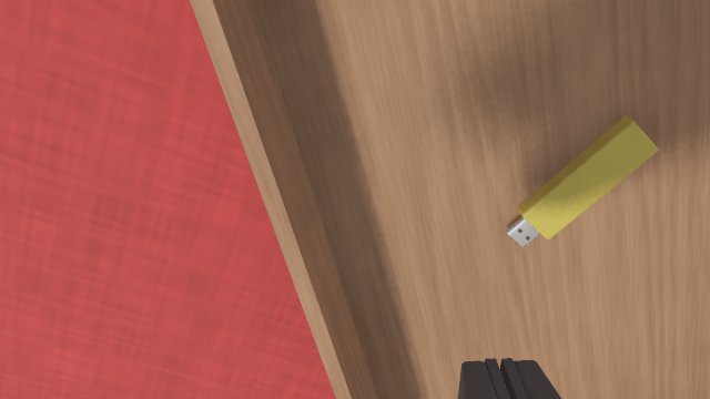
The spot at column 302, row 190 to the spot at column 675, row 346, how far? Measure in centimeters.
Approximately 14 centimetres.
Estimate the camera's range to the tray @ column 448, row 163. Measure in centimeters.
It's about 14.6 centimetres away.
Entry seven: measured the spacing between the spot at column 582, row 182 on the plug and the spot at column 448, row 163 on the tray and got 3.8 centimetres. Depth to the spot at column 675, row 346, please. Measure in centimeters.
It's 18 centimetres away.
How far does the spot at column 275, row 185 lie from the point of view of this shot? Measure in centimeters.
11.3 centimetres from the camera.
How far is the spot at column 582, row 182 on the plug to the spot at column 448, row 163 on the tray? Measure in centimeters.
The stated value is 3.8 centimetres.
